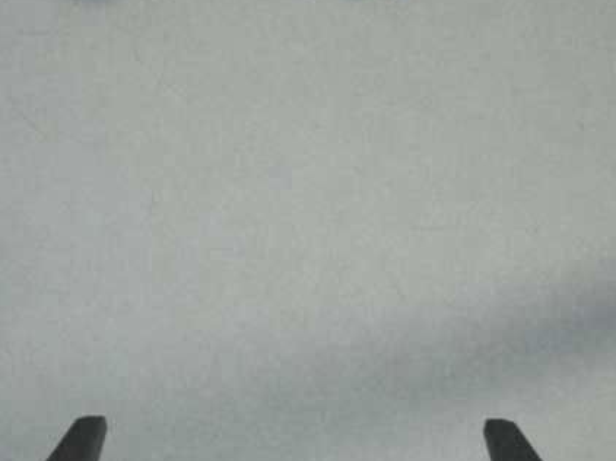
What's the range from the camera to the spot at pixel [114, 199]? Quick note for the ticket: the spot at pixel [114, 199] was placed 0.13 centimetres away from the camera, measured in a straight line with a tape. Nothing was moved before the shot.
That 0.13 centimetres doesn't fit this picture. I'd estimate 33 centimetres.
